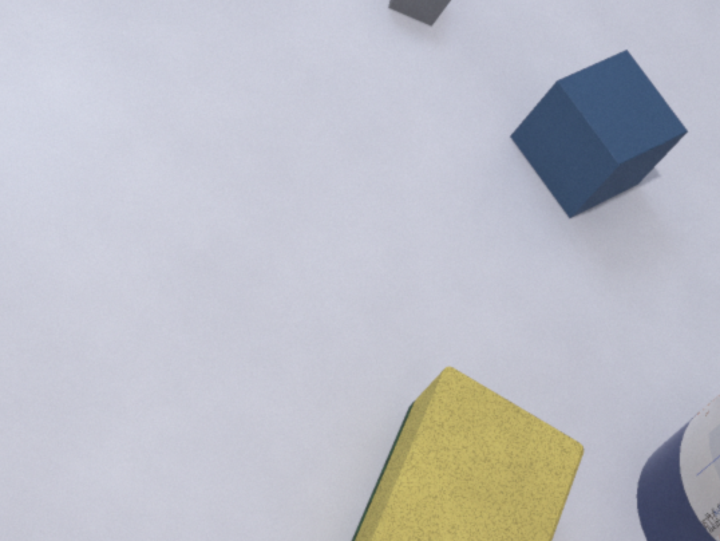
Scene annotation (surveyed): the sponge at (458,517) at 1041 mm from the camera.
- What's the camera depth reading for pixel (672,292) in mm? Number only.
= 1211
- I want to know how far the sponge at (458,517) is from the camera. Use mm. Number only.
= 1041
